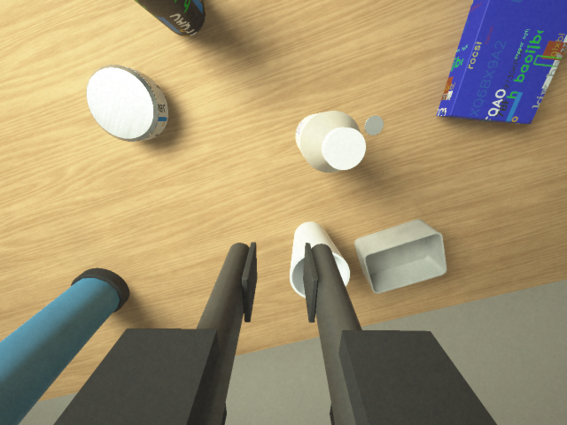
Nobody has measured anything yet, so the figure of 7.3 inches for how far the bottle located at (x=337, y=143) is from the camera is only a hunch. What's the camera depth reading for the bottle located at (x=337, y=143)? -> 6.5 inches
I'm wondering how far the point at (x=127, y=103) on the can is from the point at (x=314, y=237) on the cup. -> 11.2 inches
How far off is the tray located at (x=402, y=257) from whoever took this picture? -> 15.4 inches
